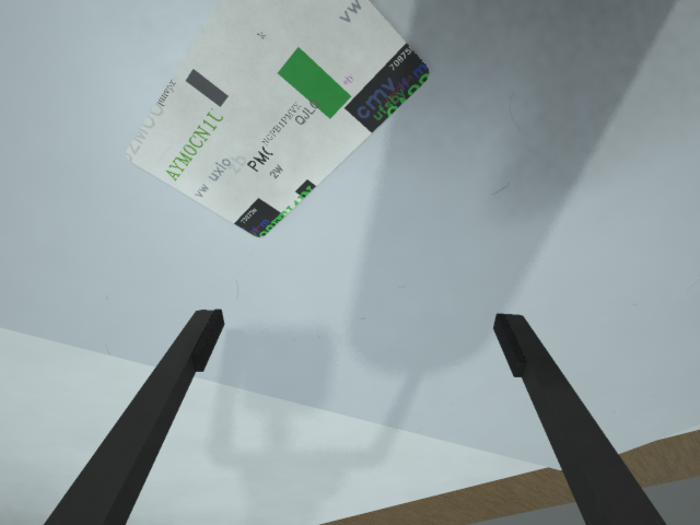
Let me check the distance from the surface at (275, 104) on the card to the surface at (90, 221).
8.7 centimetres

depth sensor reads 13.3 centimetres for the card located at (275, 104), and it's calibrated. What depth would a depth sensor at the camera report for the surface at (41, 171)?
14.9 centimetres

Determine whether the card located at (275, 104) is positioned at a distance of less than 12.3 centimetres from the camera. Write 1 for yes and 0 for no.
0

